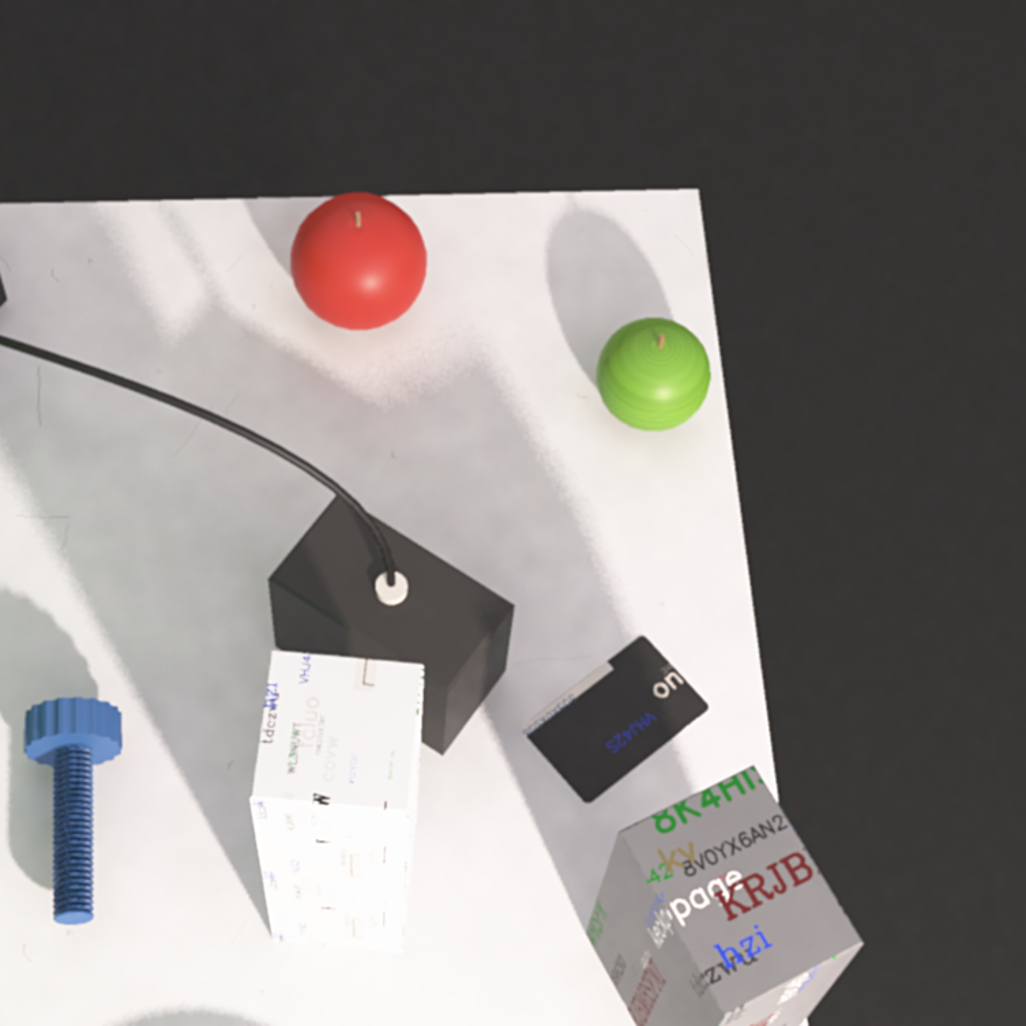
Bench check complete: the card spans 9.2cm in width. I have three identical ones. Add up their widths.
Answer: 27.6cm
